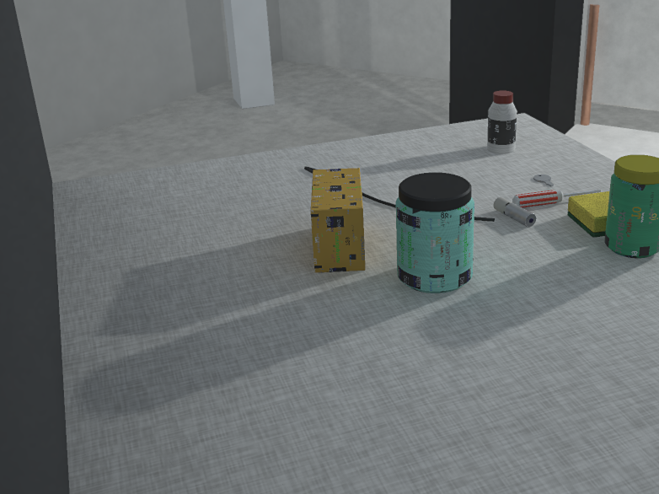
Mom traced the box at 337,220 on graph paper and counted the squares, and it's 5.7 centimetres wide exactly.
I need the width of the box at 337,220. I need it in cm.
5.7 cm
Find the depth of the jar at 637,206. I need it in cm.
~91.4 cm
